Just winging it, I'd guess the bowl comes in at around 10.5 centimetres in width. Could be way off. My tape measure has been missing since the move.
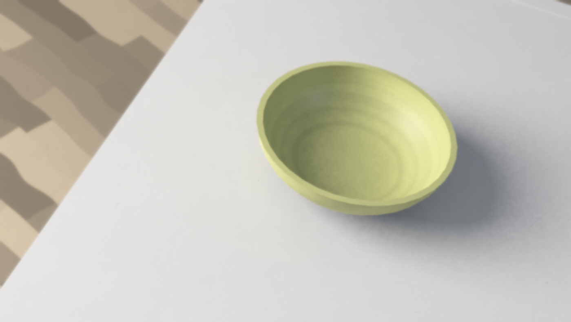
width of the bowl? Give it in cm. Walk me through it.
Depth ≈ 43.4 cm
Edges: (257, 114), (454, 163)
Size in pixels = √((454 - 257)² + (163 - 114)²) = 203 px
Focal length ≈ 940 px
Real size = depth × size in pixels / focal length = 43.4 × 203 / 940 = 9.4 cm
